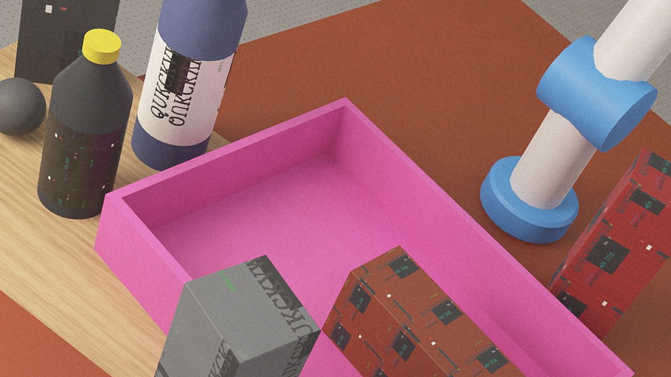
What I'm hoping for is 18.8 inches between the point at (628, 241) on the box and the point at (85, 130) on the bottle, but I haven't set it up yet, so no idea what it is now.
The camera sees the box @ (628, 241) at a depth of 37.9 inches.
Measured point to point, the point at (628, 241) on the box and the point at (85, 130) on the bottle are 19.7 inches apart.
